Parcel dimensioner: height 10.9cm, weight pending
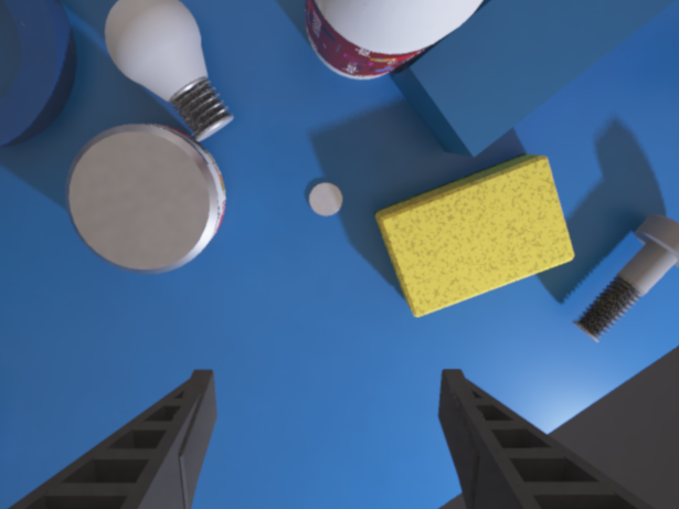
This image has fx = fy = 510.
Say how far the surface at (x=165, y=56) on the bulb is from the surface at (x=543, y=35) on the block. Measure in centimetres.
About 18.8cm
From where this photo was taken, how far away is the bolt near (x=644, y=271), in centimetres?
About 31.6cm
